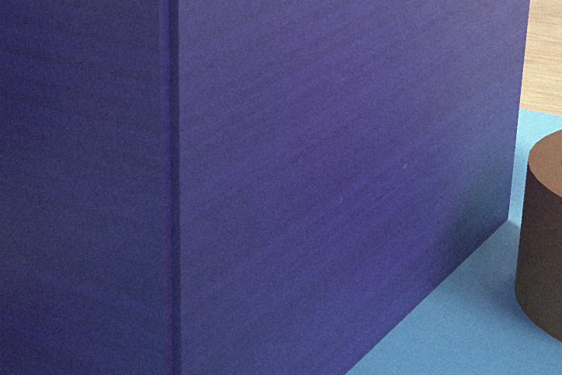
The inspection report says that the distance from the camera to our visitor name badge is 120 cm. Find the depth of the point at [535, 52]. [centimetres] 309.8cm.
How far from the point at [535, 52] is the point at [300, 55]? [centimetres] 285.5cm.
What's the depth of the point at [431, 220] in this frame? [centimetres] 42.9cm.
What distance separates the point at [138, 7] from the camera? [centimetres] 27.2cm.
